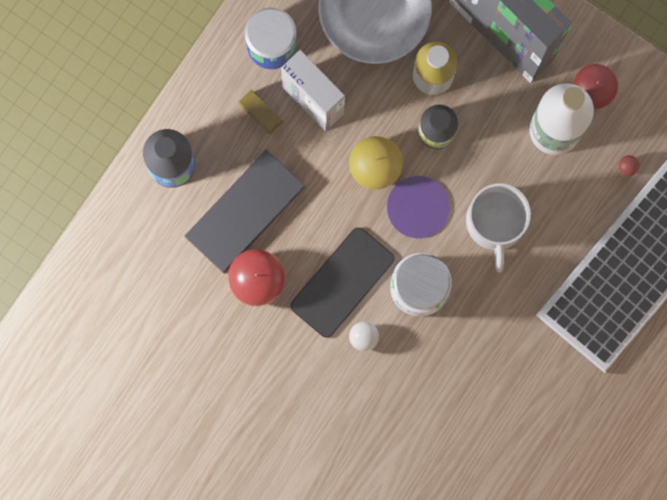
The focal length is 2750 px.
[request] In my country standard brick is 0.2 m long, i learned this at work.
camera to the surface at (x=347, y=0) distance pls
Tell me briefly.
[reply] Maybe 4.08 m.
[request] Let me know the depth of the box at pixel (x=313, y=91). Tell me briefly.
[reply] Roughly 3.89 m from the viewpoint.
